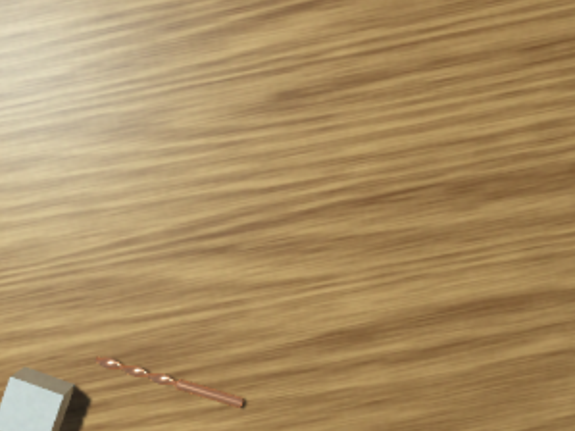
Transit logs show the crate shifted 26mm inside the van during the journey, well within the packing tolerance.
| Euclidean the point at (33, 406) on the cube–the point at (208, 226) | 111mm |
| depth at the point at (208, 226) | 421mm |
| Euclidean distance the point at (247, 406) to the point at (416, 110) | 155mm |
